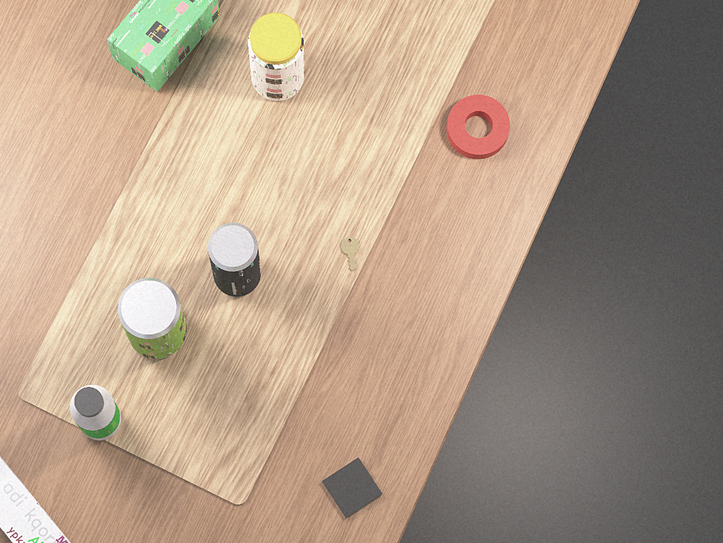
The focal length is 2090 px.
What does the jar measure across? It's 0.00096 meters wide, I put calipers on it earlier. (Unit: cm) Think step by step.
0.00096 meters can't be right, so I'll go by the picture.
Depth: about 226.6 cm
Endpoints: (249, 57), (303, 55)
Size in the image = sqrt((303 - 249)^2 + (57 - 55)^2) = 54 px
Real size = depth * size in the image / focal length = 226.6 * 54 / 2090 = 5.9 cm
